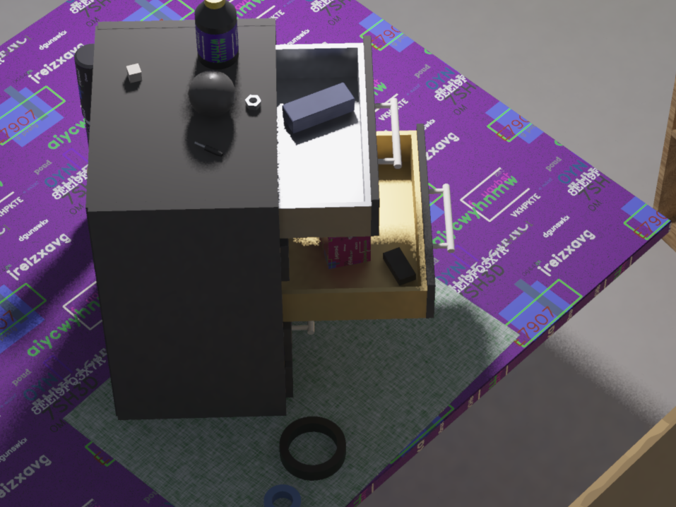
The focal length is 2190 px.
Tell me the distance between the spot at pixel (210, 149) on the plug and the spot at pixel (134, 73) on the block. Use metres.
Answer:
Approximately 0.18 metres.
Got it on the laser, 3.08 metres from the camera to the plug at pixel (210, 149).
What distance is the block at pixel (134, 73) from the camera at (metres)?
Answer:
The depth is 3.16 metres.
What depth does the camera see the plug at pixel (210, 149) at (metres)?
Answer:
3.08 metres.
